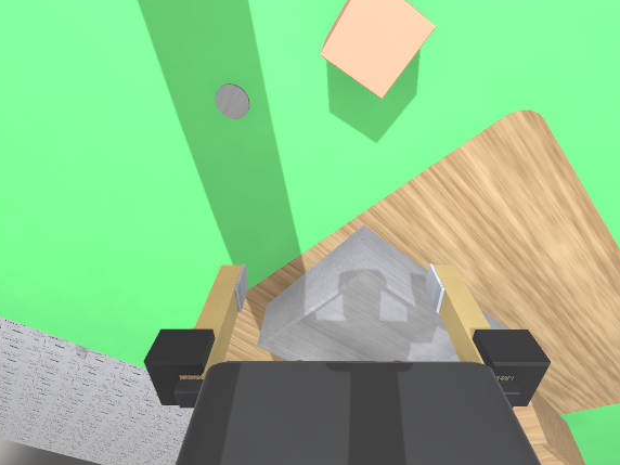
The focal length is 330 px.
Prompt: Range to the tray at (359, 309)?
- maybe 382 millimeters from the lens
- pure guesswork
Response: 328 millimeters

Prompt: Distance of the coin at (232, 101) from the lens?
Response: 208 millimeters

